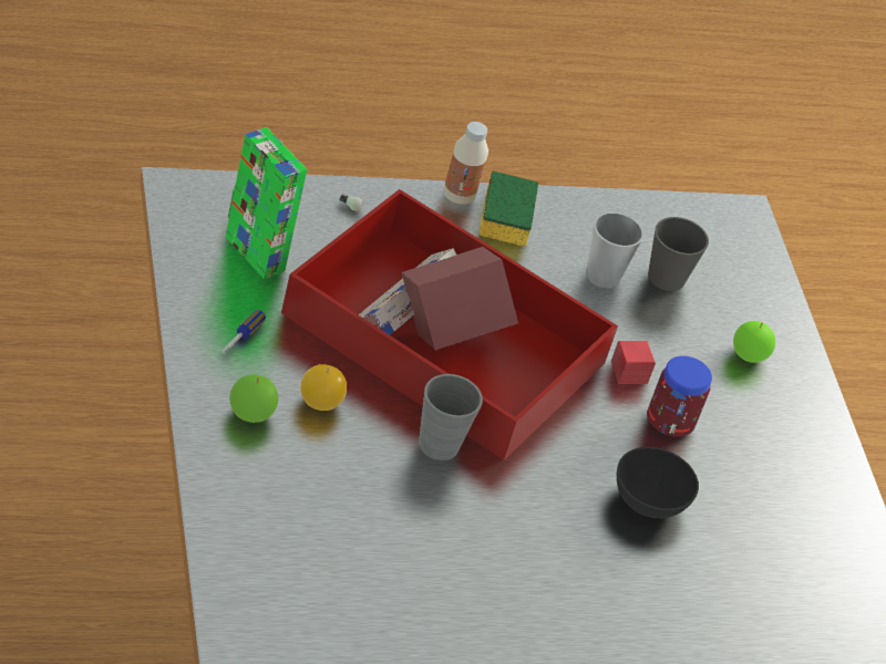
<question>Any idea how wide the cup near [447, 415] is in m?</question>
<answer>My estimate is 0.07m.</answer>
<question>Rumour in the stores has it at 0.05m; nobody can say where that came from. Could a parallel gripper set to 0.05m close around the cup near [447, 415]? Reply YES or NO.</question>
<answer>NO.</answer>
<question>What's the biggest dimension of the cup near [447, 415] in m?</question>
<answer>Looks like 0.11m.</answer>
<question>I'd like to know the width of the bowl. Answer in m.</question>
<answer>Something like 0.11m.</answer>
